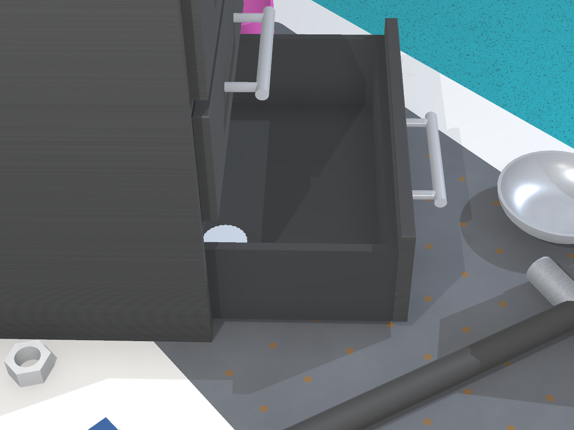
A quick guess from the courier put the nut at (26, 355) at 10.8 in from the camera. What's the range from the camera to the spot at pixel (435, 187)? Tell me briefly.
Roughly 34.4 in.

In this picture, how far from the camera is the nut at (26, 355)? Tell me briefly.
Somewhere near 32.3 in.

